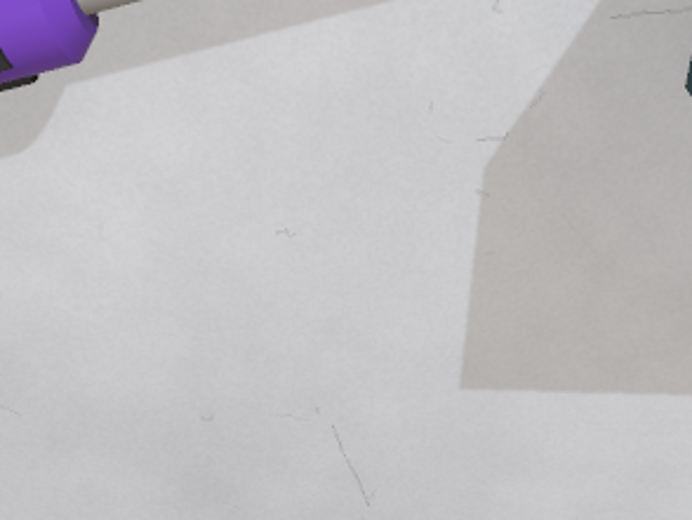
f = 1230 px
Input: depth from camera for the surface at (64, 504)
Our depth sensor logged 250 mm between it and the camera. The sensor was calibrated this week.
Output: 250 mm
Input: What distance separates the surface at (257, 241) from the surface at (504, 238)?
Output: 44 mm
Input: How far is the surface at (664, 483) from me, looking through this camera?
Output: 249 mm
